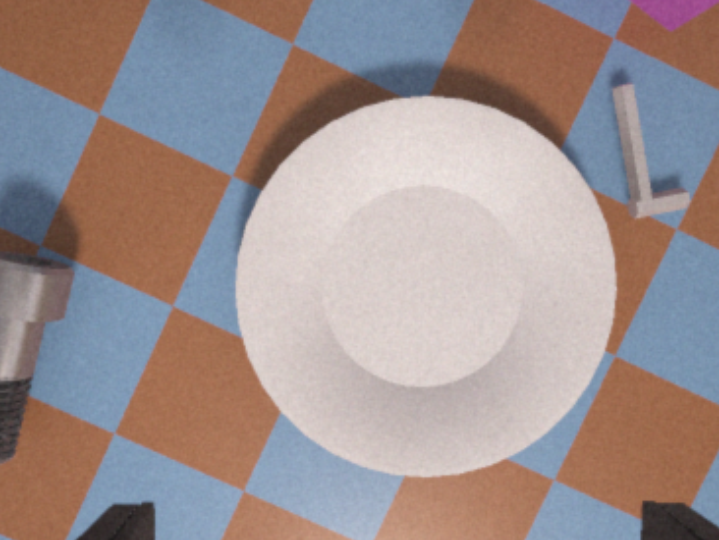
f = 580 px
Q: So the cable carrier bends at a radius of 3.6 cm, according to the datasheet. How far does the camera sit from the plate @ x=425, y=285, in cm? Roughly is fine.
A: 22 cm.
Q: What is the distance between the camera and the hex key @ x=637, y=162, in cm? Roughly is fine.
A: 22 cm.
